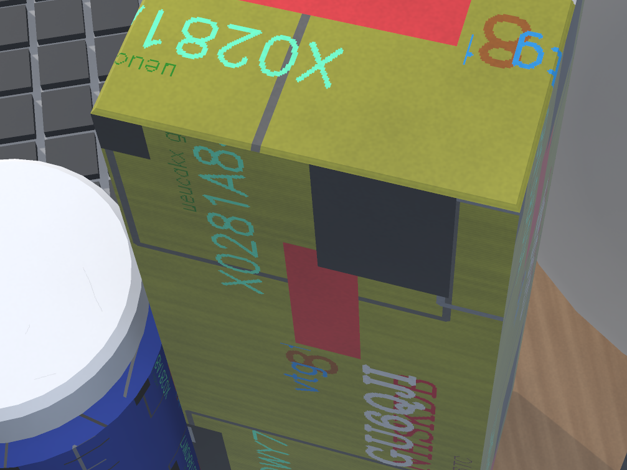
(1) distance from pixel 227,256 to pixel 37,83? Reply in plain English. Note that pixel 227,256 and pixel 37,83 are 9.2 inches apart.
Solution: 9.2 inches
